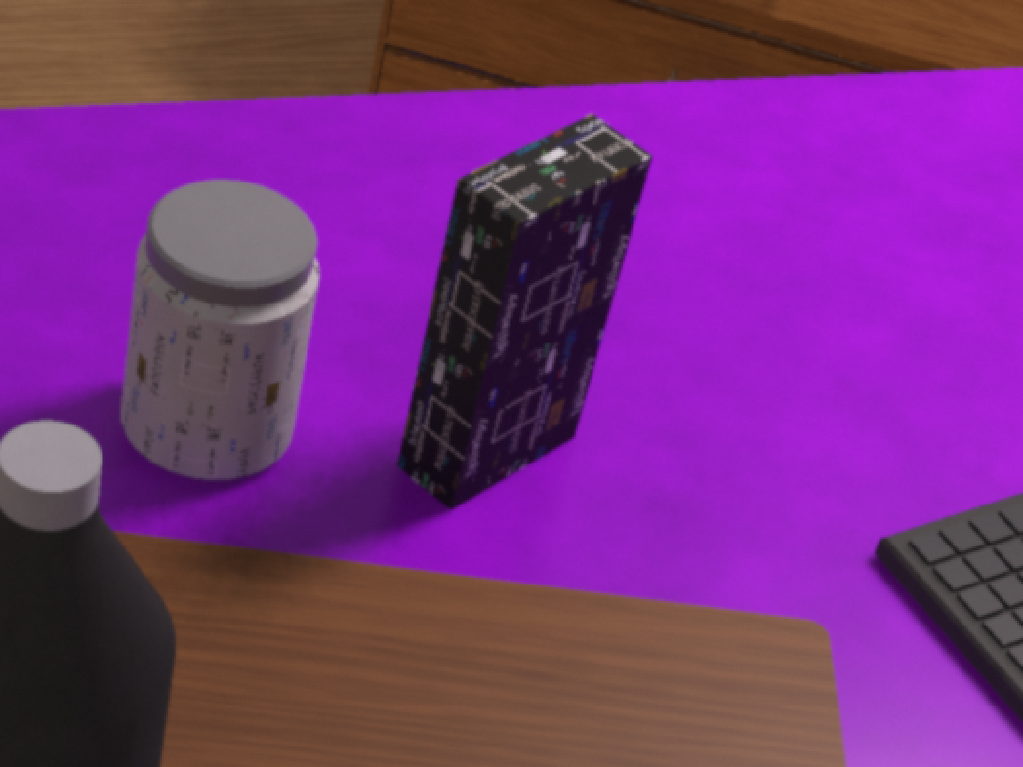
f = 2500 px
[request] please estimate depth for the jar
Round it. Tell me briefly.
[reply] It's roughly 111 cm from the lens.
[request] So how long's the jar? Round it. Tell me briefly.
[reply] around 14 cm
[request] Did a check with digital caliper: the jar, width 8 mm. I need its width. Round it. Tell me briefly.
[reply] That 8 mm doesn't fit this picture. I'd estimate 8 cm.
